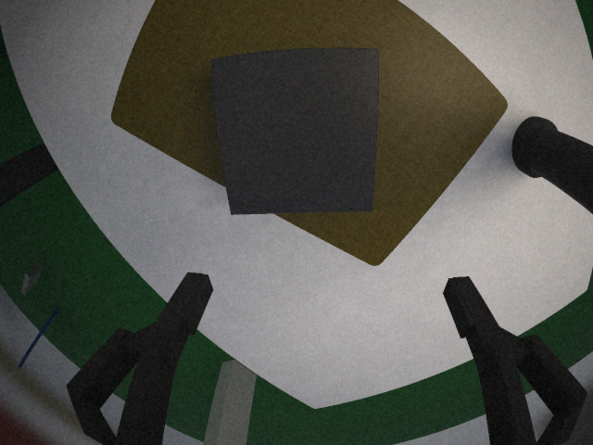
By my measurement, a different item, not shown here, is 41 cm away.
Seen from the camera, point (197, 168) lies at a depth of 34 cm.
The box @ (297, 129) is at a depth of 22 cm.
